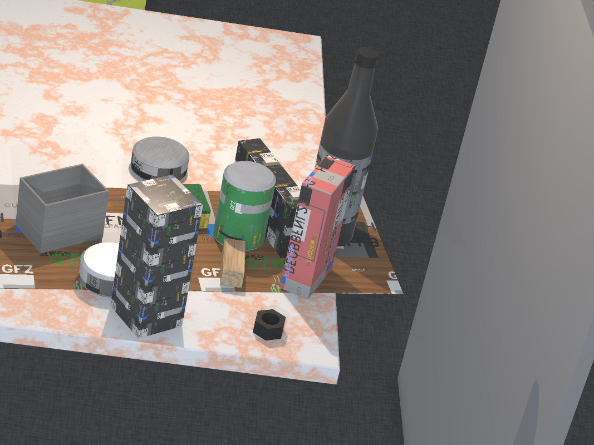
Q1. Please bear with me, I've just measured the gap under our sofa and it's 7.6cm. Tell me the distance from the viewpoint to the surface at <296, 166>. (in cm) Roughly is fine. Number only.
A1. 252

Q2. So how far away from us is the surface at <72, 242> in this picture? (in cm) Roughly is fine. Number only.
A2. 224

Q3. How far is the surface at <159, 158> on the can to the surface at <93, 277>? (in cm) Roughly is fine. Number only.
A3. 31

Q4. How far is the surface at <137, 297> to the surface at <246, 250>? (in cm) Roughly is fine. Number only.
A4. 26

